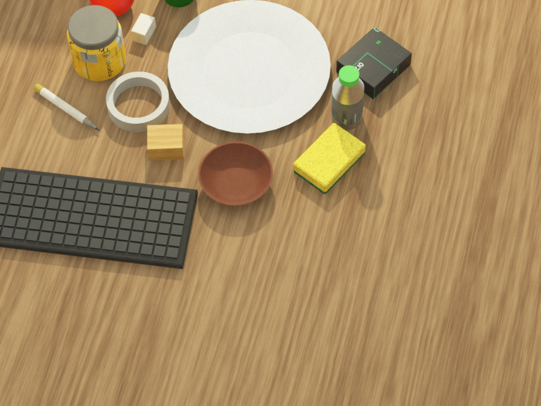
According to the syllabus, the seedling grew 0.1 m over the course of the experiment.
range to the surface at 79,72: 2.4 m
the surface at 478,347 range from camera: 2.1 m
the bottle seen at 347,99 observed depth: 2.2 m
